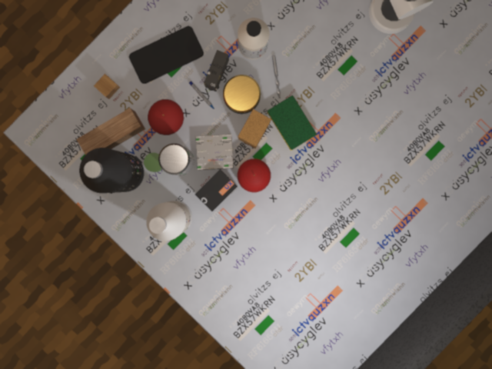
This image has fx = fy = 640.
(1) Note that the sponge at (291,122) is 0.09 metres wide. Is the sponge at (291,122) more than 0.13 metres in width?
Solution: No
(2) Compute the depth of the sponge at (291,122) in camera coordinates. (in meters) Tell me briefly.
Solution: Depth: 1.88 metres.
